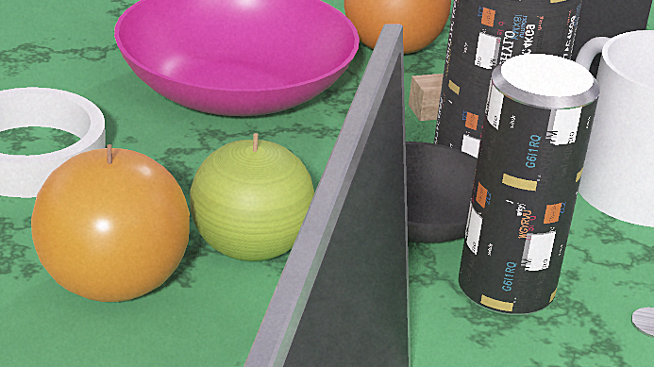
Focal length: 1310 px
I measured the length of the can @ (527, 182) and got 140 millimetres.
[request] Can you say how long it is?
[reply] 140 millimetres
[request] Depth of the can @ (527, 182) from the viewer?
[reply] 653 millimetres
